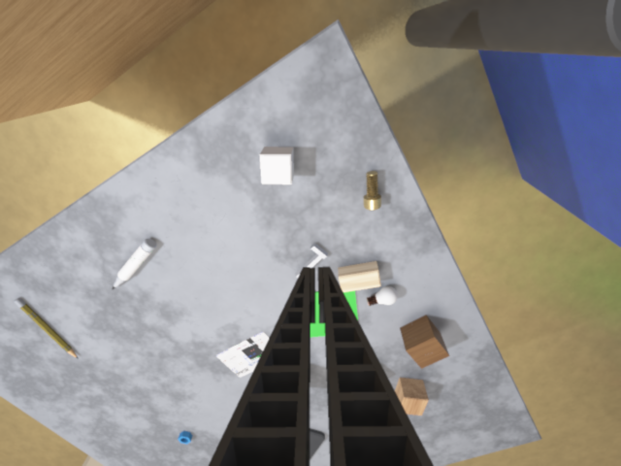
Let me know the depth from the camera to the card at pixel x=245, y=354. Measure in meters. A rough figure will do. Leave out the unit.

0.5

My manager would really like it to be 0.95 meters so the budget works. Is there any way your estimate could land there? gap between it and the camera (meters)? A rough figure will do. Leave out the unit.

0.5

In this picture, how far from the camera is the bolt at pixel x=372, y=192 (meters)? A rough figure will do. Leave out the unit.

0.36

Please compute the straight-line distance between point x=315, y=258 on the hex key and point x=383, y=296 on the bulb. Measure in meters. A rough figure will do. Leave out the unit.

0.09

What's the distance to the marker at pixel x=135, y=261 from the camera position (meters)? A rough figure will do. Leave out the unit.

0.41

